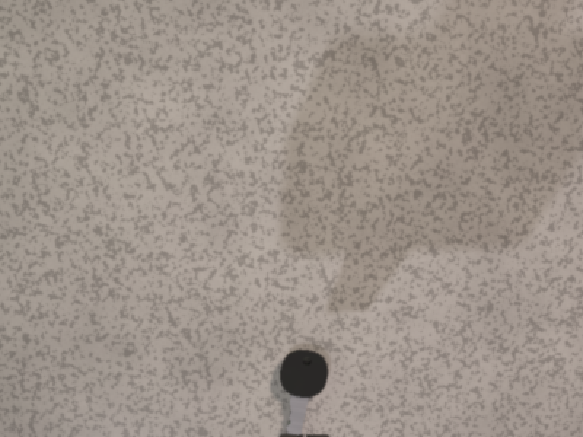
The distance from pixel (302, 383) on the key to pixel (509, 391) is 4 in.
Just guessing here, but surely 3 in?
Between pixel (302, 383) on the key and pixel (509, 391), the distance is 4 in.
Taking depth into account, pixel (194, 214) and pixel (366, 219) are 3 in apart.
